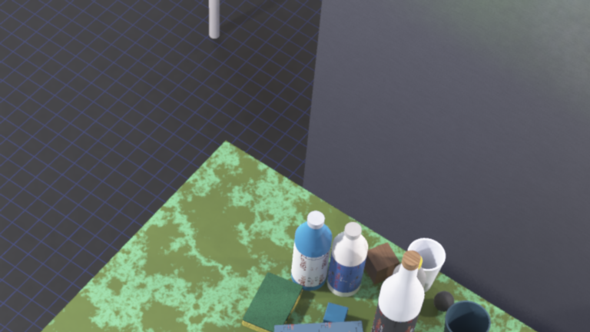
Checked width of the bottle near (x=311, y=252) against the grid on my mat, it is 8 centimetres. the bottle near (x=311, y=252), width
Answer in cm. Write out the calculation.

True size = 8.0 cm (given)
Answer: 8.0 cm
